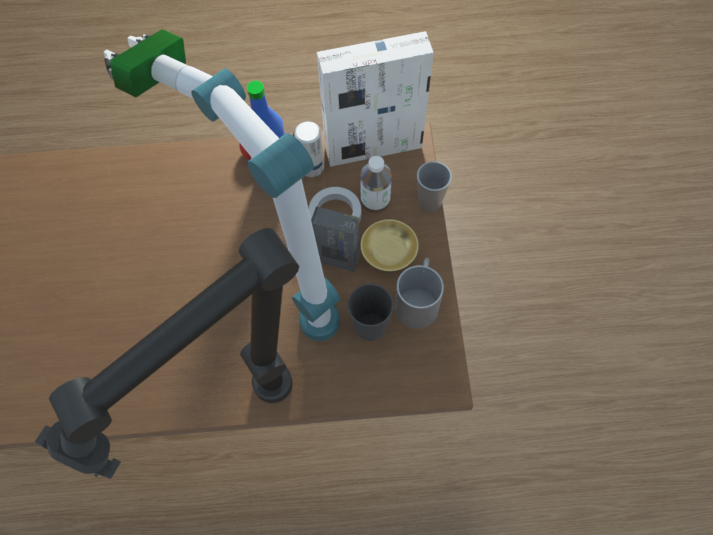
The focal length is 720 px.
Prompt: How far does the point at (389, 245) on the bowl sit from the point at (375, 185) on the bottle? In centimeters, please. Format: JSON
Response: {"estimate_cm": 13.3}

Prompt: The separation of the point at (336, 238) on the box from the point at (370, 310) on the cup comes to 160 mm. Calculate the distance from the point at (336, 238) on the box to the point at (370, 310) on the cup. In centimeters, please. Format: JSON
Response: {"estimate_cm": 16}

